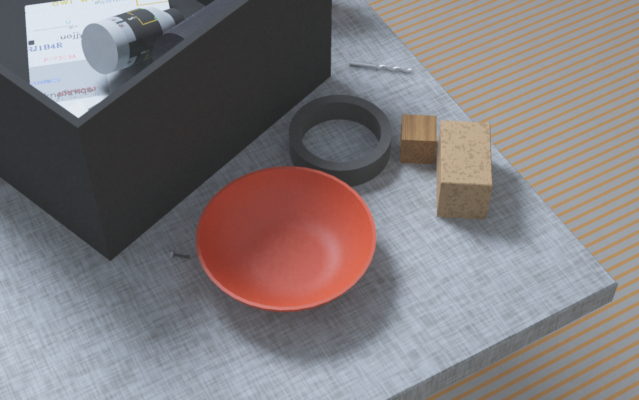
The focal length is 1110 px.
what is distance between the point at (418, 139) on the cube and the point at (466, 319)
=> about 18 cm
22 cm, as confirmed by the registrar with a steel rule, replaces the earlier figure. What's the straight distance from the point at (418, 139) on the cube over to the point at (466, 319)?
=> 22 cm
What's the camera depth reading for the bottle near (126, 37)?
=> about 124.9 cm
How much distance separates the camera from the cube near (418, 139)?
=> about 123.8 cm
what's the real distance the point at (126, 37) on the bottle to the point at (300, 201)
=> about 27.2 cm
